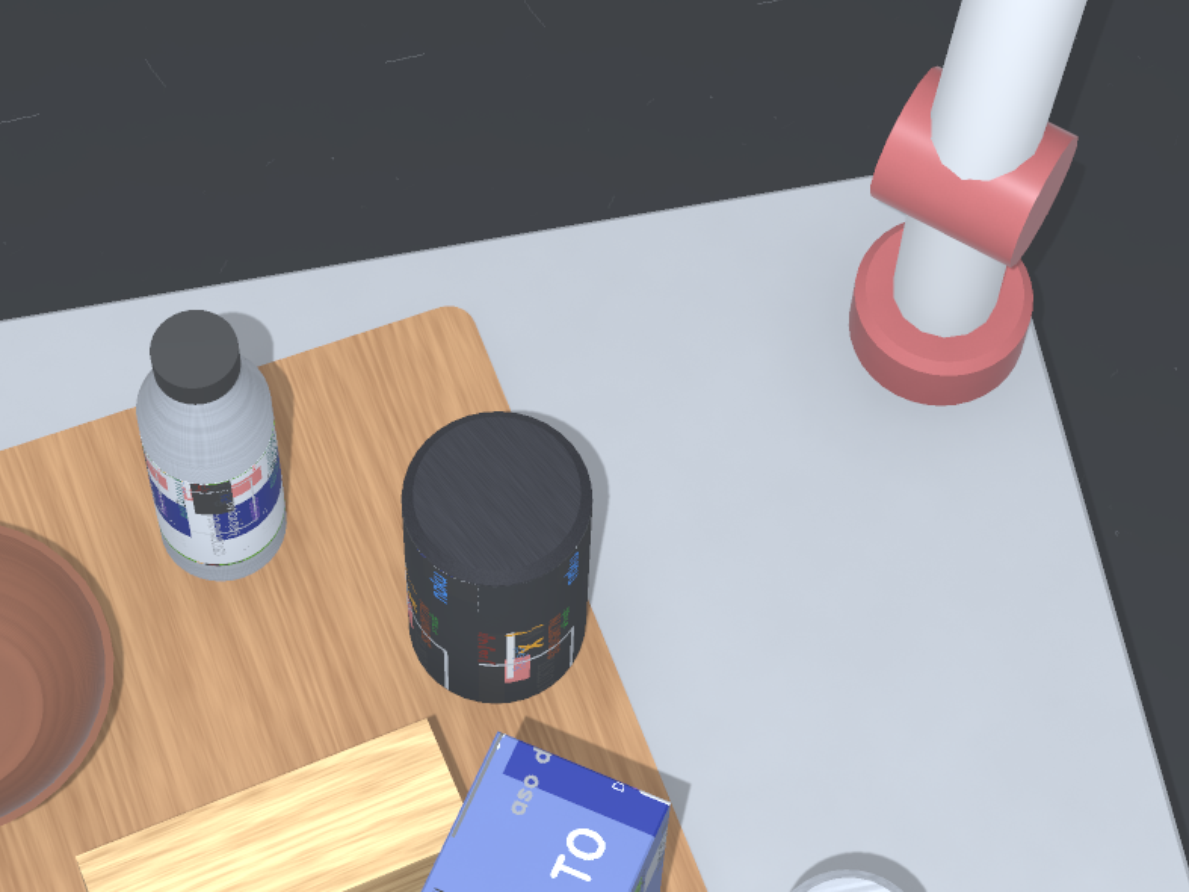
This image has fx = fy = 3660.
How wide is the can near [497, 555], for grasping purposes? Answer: 0.06 metres.
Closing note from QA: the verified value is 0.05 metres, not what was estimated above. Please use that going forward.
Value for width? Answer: 0.05 metres.
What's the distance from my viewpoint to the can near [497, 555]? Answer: 0.99 metres.
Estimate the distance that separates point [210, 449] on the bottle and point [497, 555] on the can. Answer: 0.09 metres.
